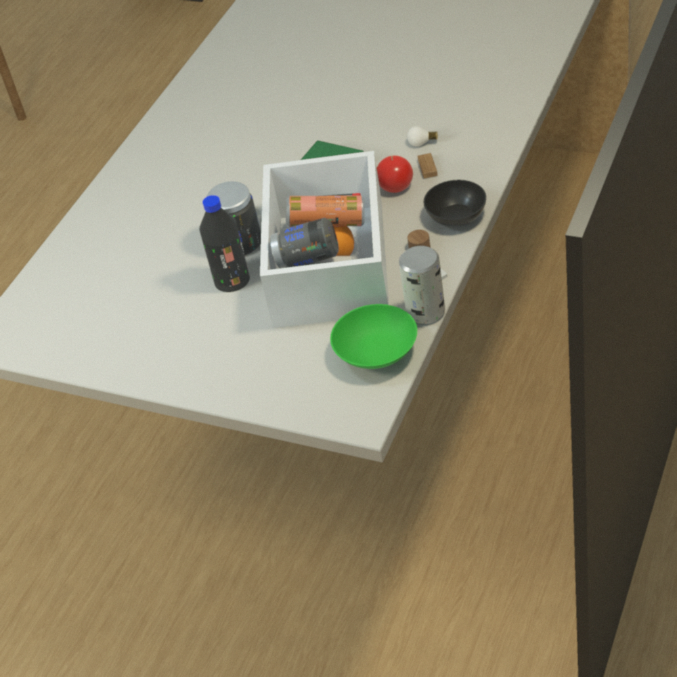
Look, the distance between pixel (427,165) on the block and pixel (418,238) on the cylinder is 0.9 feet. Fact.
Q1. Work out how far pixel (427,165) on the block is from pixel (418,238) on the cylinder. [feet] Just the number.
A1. 0.9

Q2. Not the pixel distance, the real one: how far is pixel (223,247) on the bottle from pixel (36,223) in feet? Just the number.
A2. 5.9

